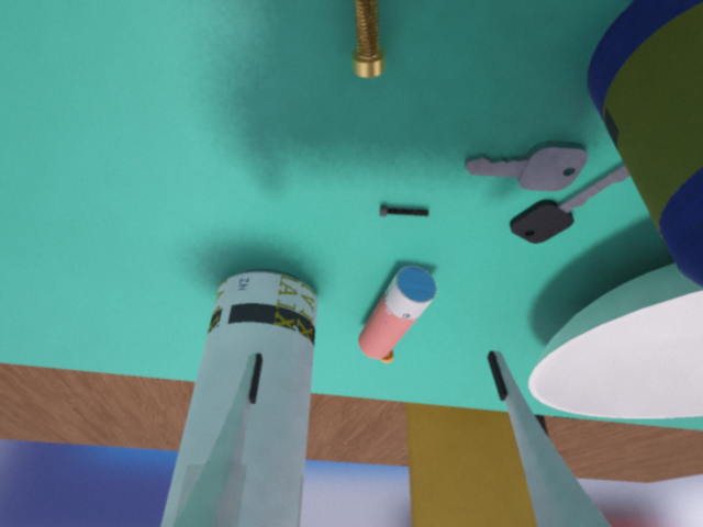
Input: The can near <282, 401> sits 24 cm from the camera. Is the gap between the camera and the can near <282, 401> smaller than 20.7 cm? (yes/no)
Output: No.
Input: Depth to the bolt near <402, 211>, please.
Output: 23.1 cm.
